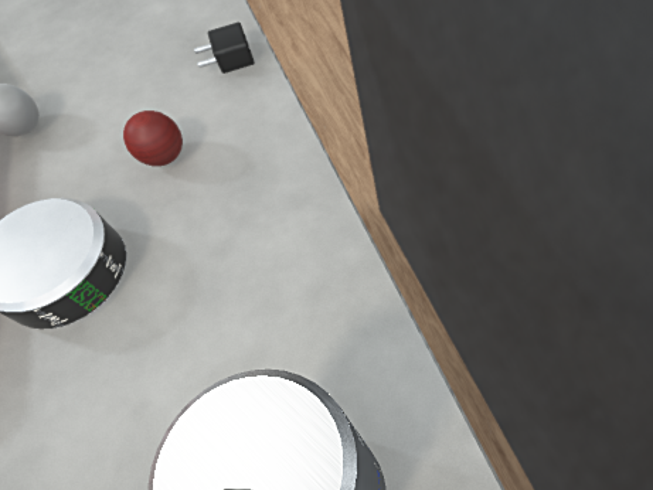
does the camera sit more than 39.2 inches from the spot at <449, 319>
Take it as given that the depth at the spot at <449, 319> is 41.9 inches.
Yes

